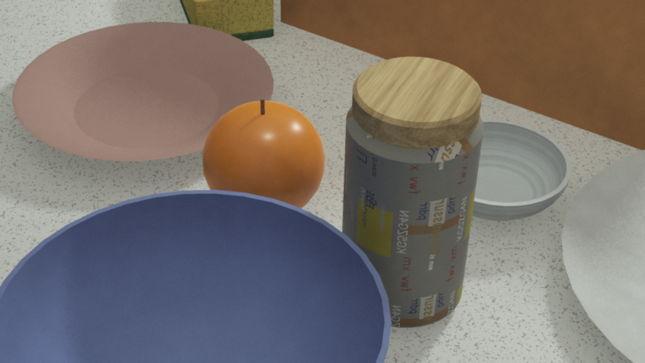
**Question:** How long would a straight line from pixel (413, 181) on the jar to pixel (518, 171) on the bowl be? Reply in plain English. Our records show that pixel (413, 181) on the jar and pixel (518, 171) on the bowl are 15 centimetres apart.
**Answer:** 15 centimetres, as you mentioned.

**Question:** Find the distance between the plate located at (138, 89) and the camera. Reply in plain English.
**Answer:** Depth: 59 centimetres.

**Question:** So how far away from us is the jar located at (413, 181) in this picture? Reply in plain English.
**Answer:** 39 centimetres.

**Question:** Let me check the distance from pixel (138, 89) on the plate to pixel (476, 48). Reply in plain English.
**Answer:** Straight line: 19 centimetres.

